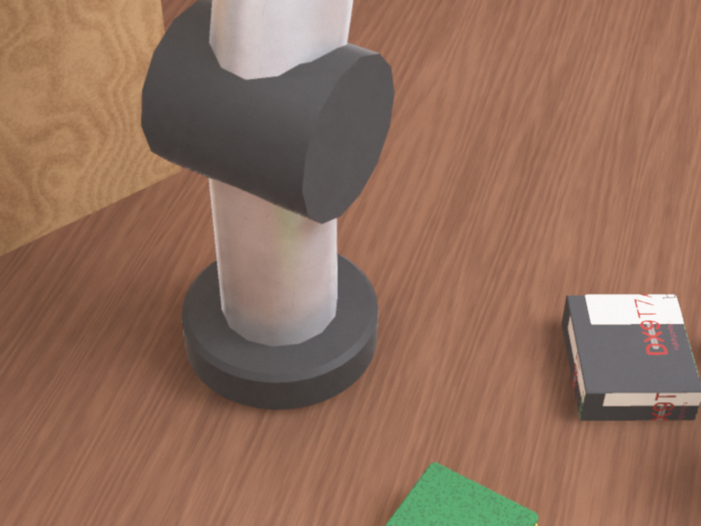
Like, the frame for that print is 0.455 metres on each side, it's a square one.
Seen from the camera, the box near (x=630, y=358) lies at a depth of 0.789 metres.
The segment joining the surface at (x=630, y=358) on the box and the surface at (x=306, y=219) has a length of 0.236 metres.
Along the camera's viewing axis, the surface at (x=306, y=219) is 0.72 metres out.
